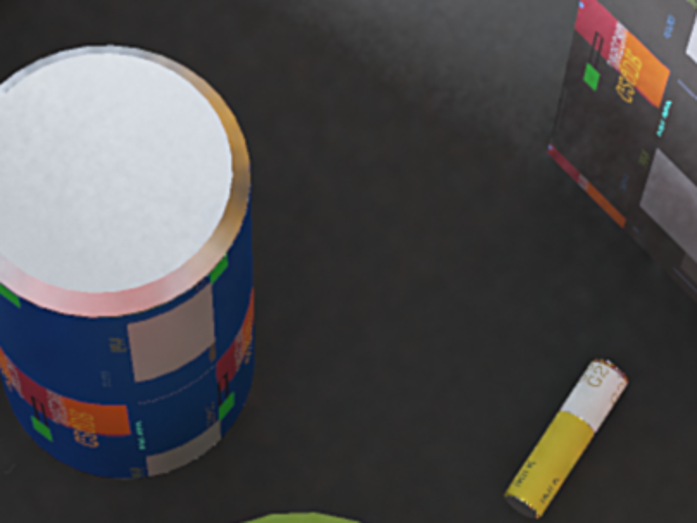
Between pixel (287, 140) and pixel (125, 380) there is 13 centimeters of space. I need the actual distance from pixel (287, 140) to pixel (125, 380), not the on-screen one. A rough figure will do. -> 13 centimeters
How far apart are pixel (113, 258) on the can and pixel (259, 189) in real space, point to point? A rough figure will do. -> 14 centimeters
